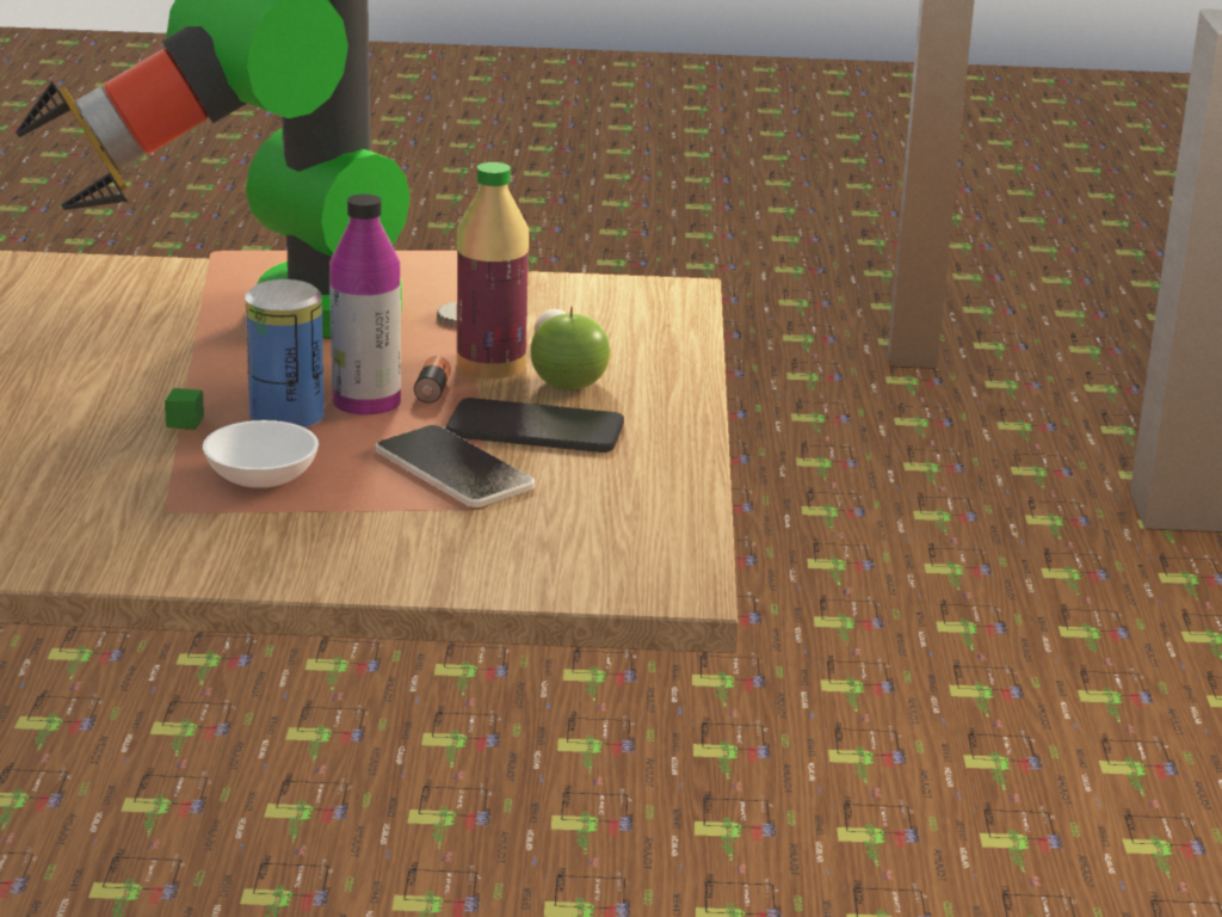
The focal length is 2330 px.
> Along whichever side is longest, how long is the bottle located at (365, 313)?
20 centimetres.
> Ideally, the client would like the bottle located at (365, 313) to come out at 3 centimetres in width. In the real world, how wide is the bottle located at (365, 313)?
6 centimetres.
